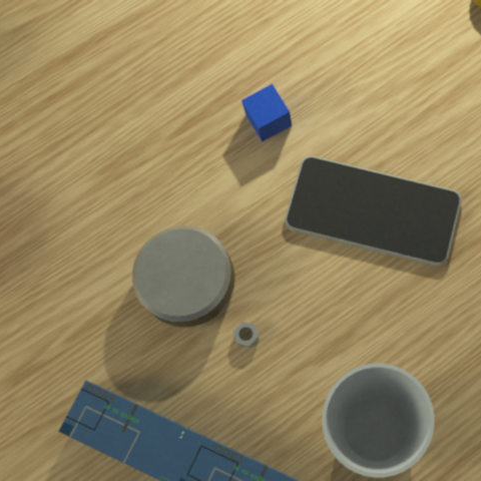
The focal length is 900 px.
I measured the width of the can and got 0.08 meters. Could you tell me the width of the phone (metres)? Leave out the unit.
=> 0.067
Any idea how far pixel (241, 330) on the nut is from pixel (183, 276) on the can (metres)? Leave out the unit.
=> 0.062
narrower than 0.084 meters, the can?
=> yes
